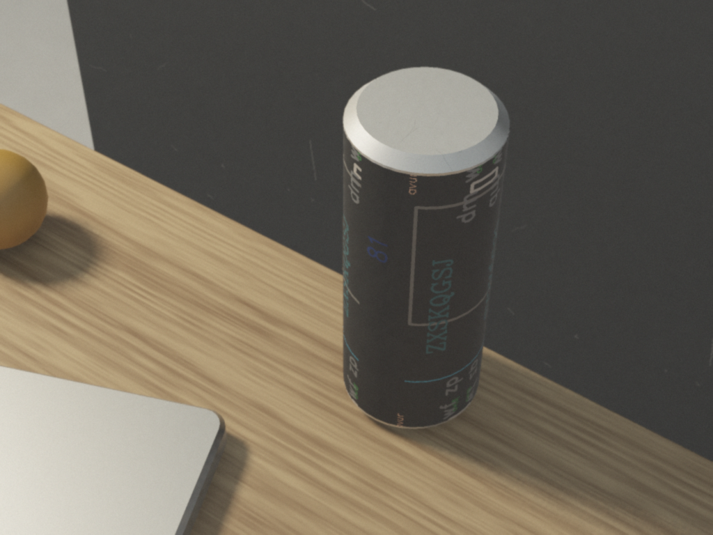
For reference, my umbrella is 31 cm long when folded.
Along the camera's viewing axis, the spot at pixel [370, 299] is 42.4 cm out.
